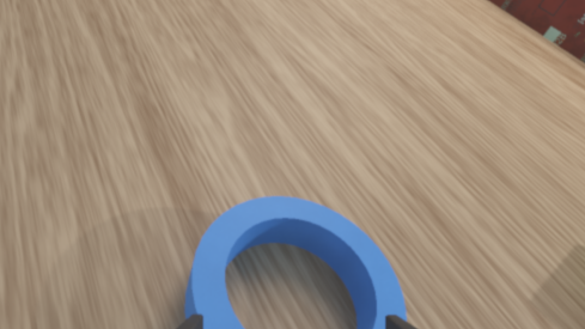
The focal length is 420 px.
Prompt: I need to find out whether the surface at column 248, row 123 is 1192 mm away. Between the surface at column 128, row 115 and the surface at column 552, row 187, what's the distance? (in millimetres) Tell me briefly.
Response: Approximately 349 mm.

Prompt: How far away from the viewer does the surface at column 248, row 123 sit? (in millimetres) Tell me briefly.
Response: Around 315 mm.

